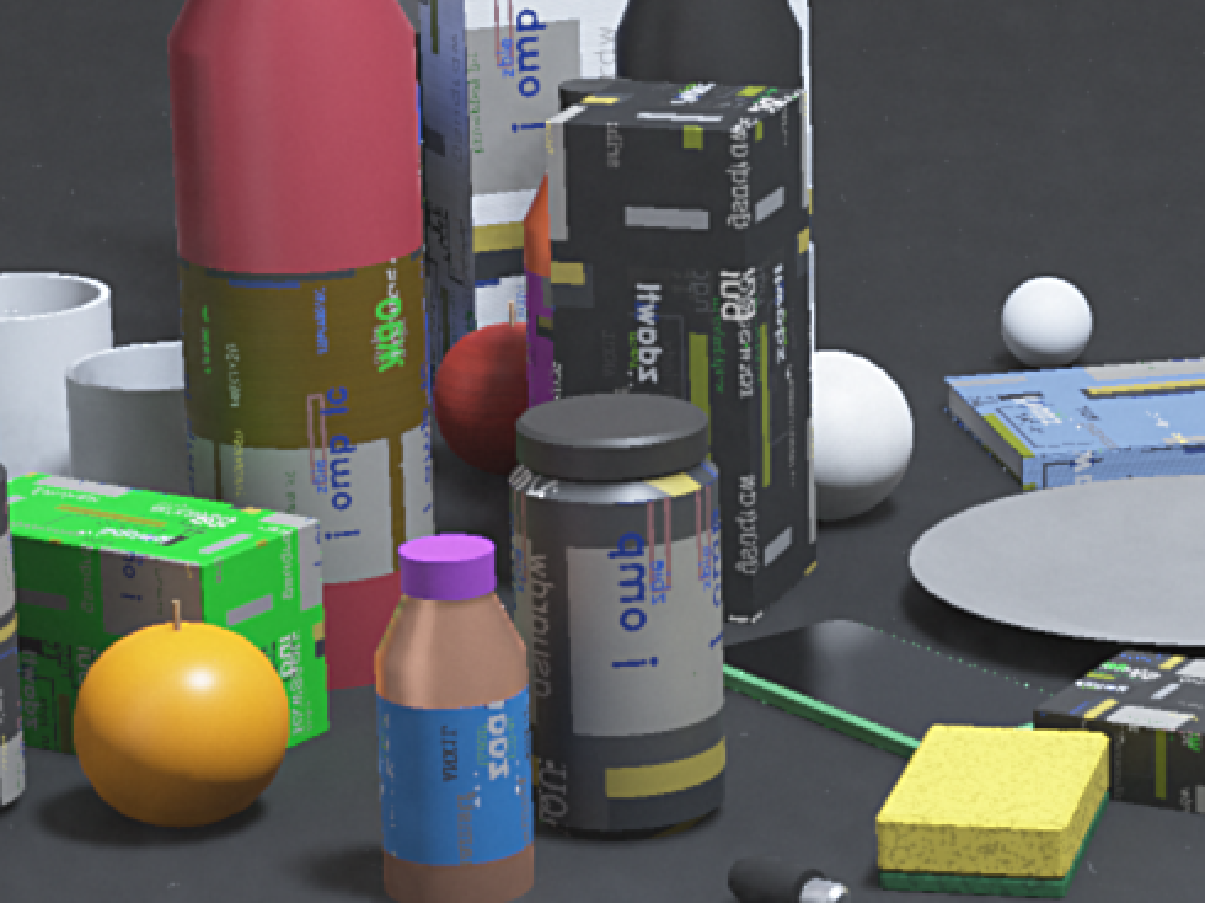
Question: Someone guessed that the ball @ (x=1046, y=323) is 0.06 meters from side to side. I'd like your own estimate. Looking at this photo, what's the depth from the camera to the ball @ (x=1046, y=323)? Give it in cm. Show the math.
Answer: Real span ≈ 3.9 cm
Edge pixels: (1015, 292), (1078, 355)
Span in pixels = sqrt((1078 - 1015)^2 + (355 - 292)^2) = 89 px
Focal length ≈ 5480 px
Distance from the camera = focal length * real span / span in pixels = 5480 * 3.9 / 89 = 240.1 cm
